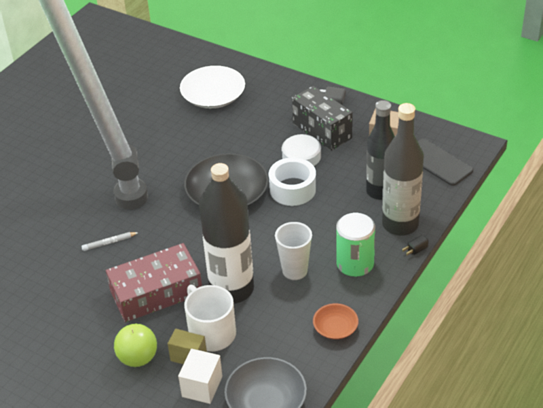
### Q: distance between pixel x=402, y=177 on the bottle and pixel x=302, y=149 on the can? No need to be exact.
It comes to 0.3 metres.

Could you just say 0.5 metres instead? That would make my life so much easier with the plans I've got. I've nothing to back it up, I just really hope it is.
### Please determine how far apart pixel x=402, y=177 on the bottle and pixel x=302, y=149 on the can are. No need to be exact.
Estimated: 0.3 metres.

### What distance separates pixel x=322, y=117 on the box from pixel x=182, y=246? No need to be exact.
I'd say 0.5 metres.

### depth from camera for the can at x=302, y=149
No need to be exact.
Close to 2.3 metres.

